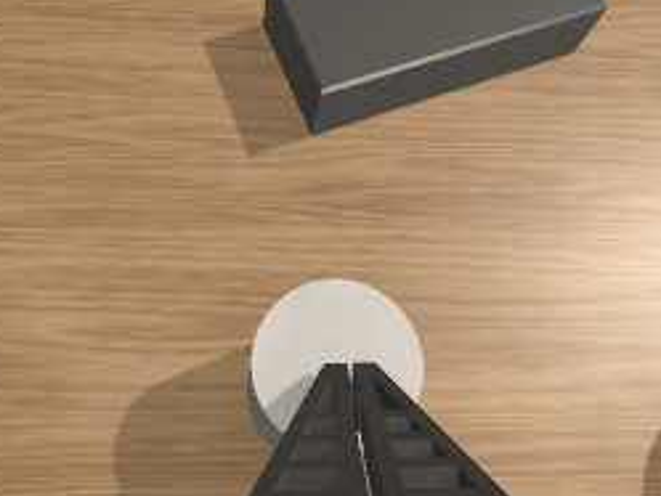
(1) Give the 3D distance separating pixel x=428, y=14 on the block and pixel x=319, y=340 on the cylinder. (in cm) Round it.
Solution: Taking depth into account, pixel x=428, y=14 on the block and pixel x=319, y=340 on the cylinder are 11cm apart.
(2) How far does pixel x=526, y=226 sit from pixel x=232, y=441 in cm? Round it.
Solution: Going straight from pixel x=232, y=441 to pixel x=526, y=226 covers 11cm.
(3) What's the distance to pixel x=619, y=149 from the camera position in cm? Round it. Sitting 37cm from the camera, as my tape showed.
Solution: Relative to the camera, pixel x=619, y=149 sits at a depth of 37cm.
